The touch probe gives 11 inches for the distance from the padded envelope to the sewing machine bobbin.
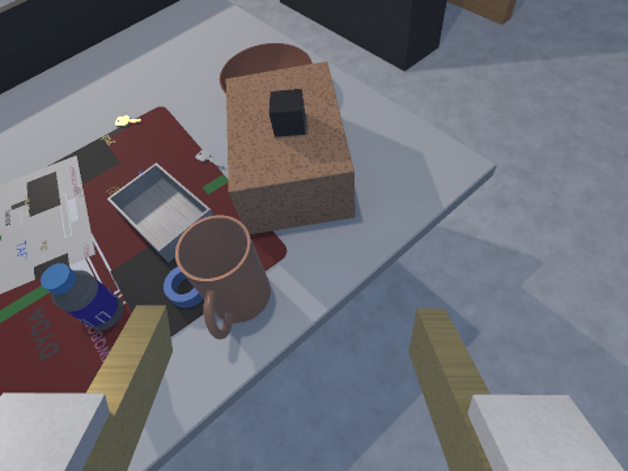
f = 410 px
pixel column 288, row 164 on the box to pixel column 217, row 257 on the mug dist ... 5 inches.
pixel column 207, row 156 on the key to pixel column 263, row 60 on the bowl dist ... 9 inches.
